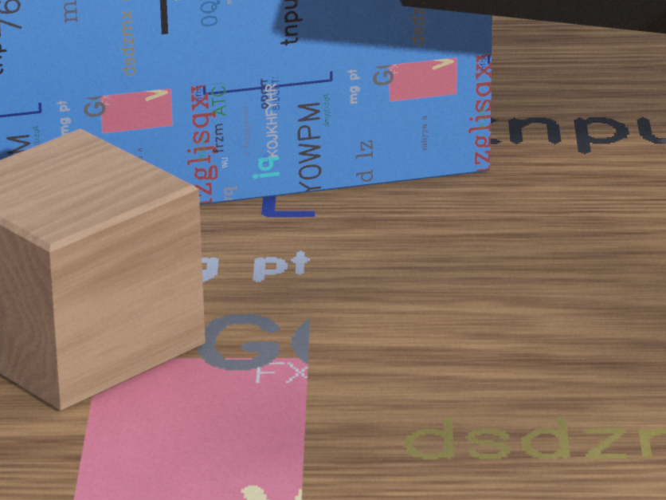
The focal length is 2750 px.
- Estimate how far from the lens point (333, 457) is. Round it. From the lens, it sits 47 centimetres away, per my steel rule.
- 47 centimetres
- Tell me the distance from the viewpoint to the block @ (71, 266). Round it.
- 47 centimetres
